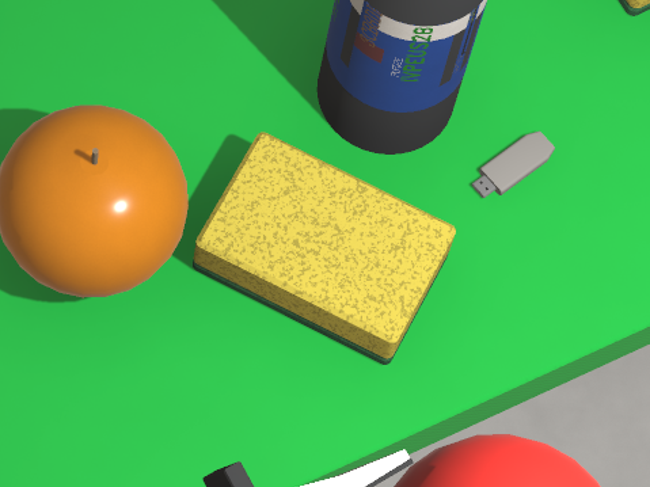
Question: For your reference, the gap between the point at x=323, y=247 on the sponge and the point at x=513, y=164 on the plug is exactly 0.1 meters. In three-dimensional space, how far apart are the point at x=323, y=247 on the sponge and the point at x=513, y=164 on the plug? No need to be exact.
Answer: 0.1 meters

